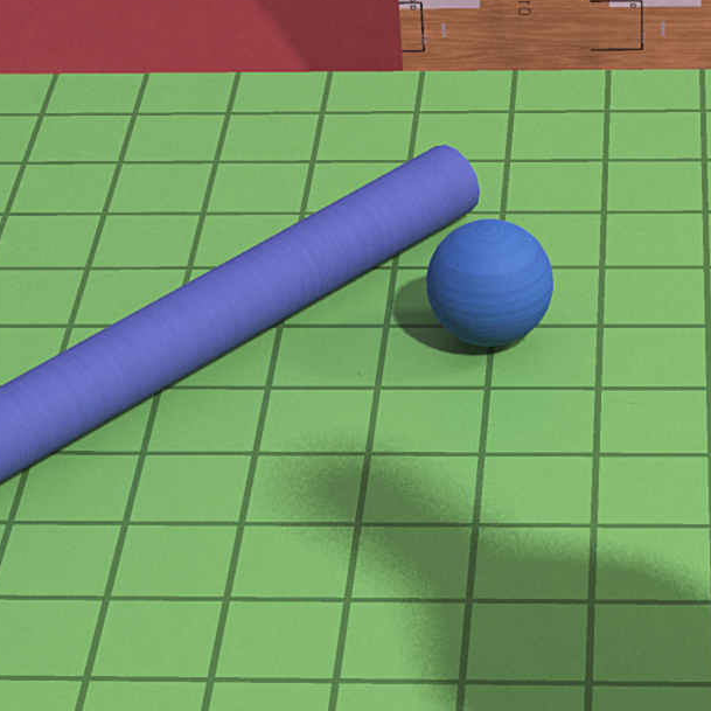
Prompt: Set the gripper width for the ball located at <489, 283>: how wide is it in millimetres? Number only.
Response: 39

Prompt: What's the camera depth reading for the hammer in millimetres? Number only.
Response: 845

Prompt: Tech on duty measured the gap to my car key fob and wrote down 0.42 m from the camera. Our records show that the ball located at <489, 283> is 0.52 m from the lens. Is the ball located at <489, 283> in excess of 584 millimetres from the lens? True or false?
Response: false

